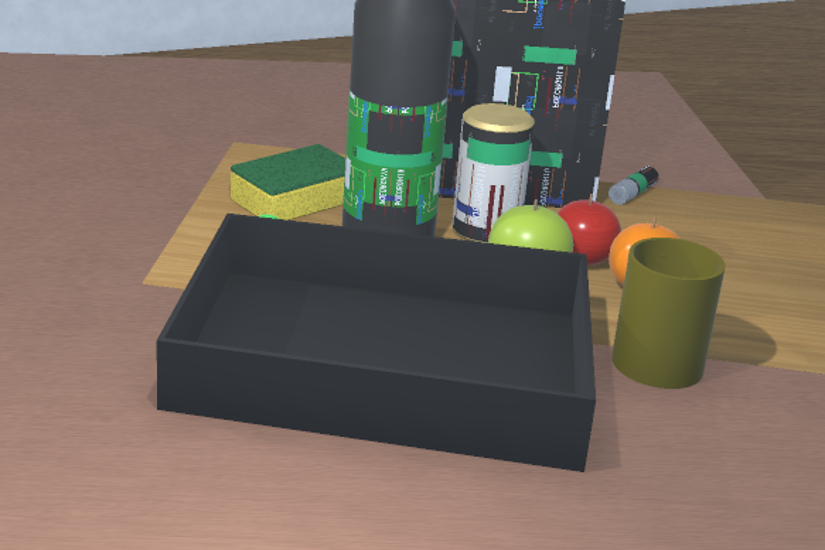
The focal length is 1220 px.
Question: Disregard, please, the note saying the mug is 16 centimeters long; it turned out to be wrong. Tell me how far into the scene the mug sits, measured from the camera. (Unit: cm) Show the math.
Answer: Actual span ≈ 11.8 cm
Opposite edges: (651, 385), (681, 239)
Span in pixels = √((681 − 651)² + (385 − 239)²) = 149 px
Distance from the camera = focal length × actual span / span in pixels = 1220 × 11.8 / 149 = 96.6 cm
